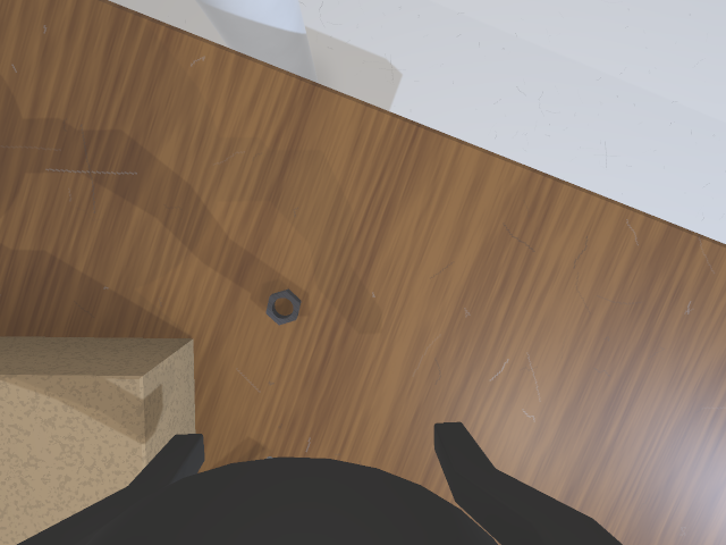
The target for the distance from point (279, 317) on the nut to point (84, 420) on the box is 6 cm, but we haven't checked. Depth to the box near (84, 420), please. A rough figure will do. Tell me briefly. Close to 15 cm.
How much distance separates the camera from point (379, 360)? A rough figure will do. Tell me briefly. Around 20 cm.
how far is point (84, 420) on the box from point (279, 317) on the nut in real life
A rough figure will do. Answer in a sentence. It comes to 8 cm.
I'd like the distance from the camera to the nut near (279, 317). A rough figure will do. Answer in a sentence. The depth is 19 cm.
